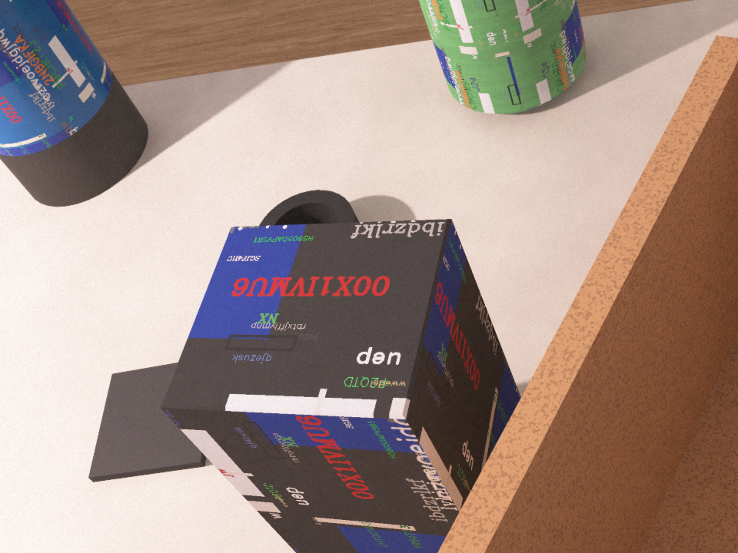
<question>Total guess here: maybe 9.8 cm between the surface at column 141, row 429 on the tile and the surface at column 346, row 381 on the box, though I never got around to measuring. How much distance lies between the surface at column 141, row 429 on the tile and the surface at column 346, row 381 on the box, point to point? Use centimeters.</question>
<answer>19.2 centimetres</answer>
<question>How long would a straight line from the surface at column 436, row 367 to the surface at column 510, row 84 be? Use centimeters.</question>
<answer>22.1 centimetres</answer>
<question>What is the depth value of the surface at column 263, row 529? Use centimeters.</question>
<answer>36.6 centimetres</answer>
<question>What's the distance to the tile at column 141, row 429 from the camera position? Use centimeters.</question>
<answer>40.9 centimetres</answer>
